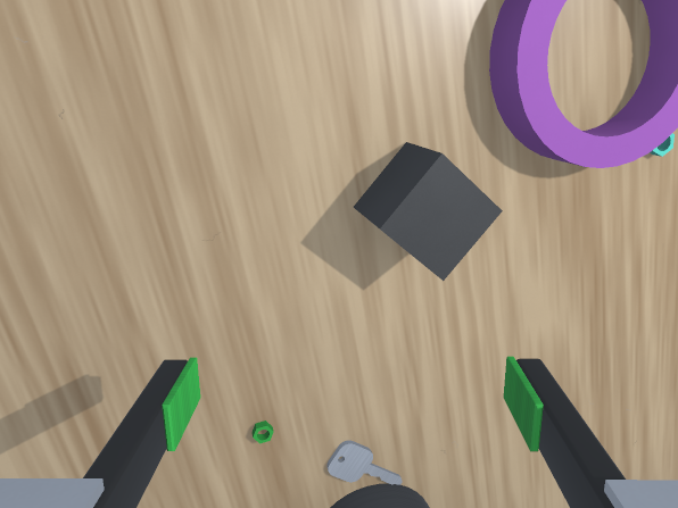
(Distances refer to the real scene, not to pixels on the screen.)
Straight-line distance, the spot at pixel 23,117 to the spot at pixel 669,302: 36.1 cm.
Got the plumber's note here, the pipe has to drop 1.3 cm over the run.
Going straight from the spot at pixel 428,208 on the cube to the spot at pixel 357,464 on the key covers 16.1 cm.
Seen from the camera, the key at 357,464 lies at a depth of 31.1 cm.
